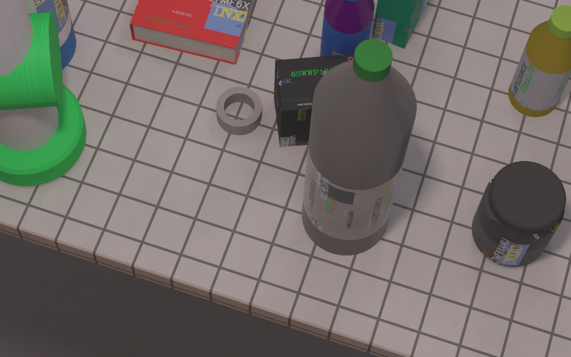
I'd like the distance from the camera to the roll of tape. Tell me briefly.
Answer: In camera coordinates, the roll of tape has a depth of 1255 mm.
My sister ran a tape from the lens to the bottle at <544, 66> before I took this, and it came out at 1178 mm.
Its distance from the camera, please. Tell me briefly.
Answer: The z-distance from the camera to the bottle at <544, 66> is 1178 mm.
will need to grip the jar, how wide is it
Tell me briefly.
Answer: The span of the jar from edge to edge is 76 mm.
